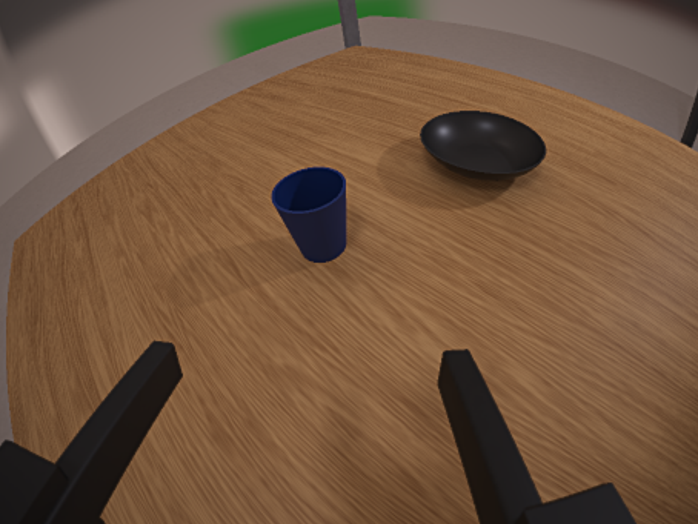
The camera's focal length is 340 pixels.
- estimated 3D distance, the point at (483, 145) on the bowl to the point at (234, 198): 38.2 centimeters
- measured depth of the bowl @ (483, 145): 47.5 centimeters
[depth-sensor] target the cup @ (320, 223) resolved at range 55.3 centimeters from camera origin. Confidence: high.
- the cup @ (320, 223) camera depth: 55.3 centimeters
